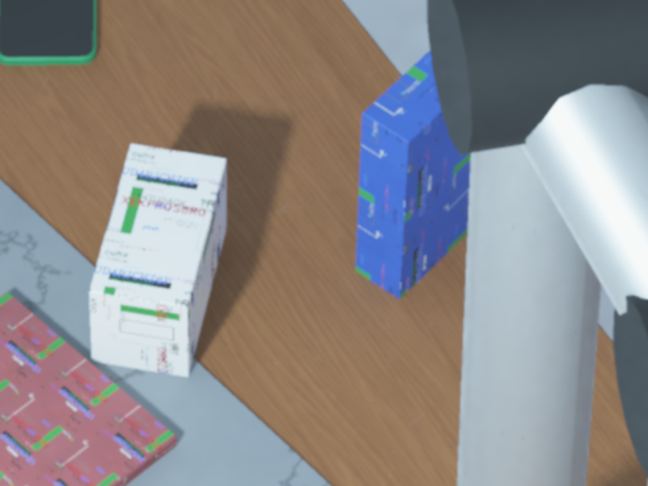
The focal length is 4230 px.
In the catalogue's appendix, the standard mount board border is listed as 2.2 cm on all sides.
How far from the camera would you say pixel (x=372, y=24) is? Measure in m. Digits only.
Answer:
3.87
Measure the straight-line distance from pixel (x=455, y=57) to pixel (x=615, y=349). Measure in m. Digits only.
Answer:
0.17
